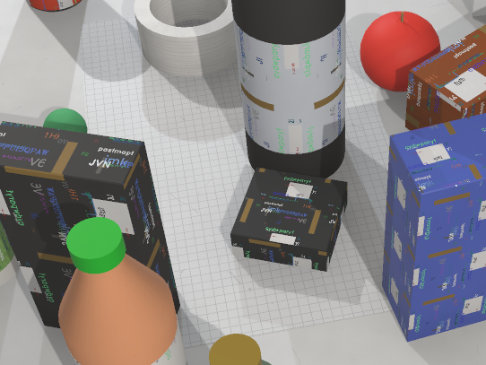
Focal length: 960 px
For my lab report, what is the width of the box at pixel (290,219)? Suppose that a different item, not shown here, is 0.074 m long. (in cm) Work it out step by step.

Distance ~ 77.8 cm
Opposite edges: (239, 209), (339, 227)
Size in the image = sqrt((339 - 239)**2 + (227 - 209)**2) = 102 px
Actual size = distance * size in the image / focal length = 77.8 * 102 / 960 = 8.3 cm
